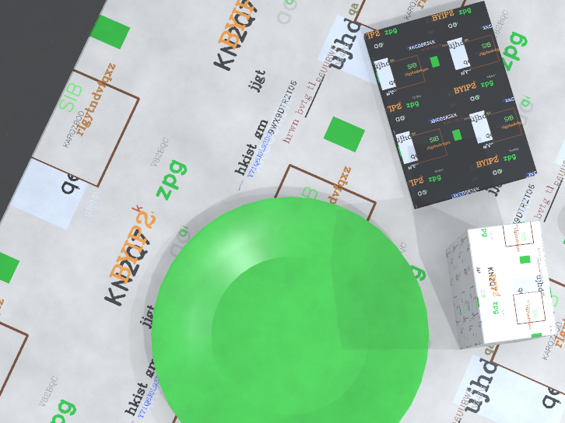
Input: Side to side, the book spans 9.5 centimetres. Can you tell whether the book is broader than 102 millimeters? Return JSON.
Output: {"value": false}
